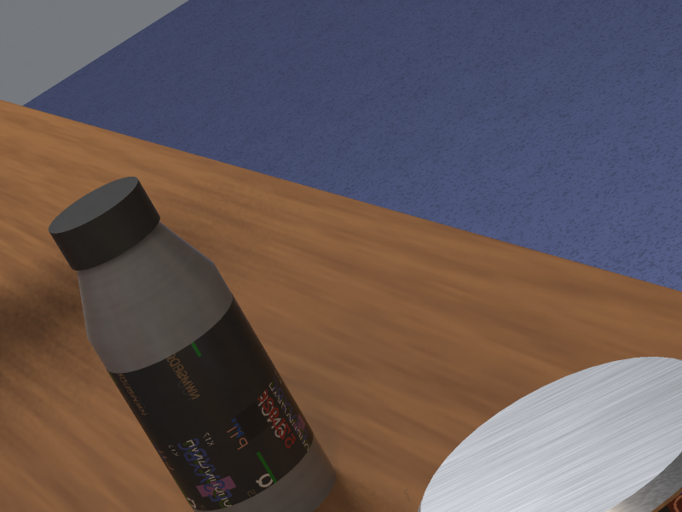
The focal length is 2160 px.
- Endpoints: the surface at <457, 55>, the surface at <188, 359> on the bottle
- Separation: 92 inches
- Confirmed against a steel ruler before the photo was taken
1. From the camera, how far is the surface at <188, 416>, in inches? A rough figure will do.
About 18 inches.
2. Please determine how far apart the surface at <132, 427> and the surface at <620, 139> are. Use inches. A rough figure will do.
About 66 inches.
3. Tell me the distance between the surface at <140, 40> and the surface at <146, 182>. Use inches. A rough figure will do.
About 122 inches.
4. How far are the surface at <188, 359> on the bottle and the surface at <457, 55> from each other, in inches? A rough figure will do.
92 inches.
